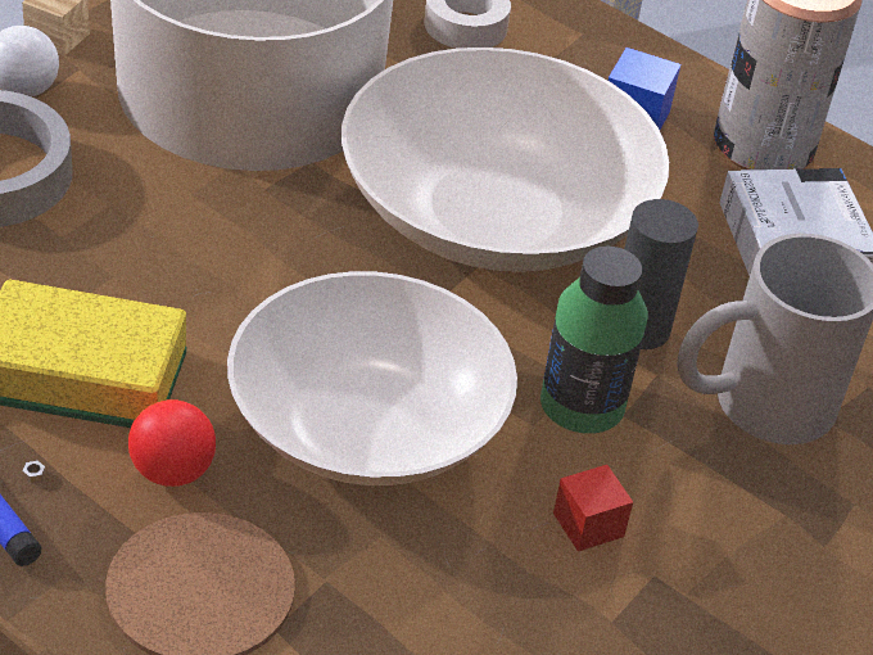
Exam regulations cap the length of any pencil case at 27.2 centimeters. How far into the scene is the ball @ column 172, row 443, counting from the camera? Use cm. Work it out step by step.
True size ≈ 4.1 cm
Edge pixels: (129, 443), (215, 443)
Size in the image = 215 − 129 = 86 px
Focal length ≈ 1790 px
Depth = focal length × true size ÷ size in the image = 1790 × 4.1 ÷ 86 = 85.3 cm
